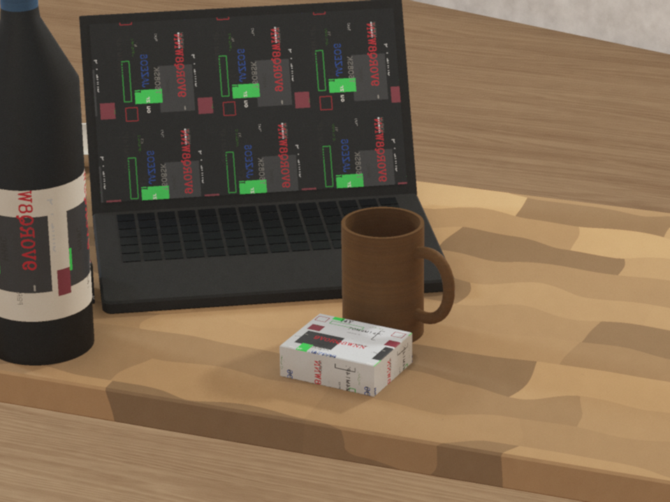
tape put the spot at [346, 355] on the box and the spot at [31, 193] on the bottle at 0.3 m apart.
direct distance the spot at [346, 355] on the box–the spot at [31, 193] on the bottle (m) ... 0.3
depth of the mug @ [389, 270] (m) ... 2.1
